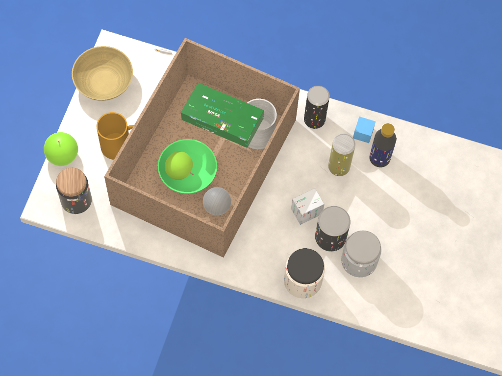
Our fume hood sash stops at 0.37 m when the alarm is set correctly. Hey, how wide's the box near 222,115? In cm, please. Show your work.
Distance ≈ 292.7 cm
Edge pixels: (214, 133), (230, 96)
Size in the image = sqrt((230 - 214)^2 + (133 - 96)^2) = 40 px
Focal length ≈ 1260 px
Real size = distance * size in the image / focal length = 292.7 * 40 / 1260 = 9.3 cm
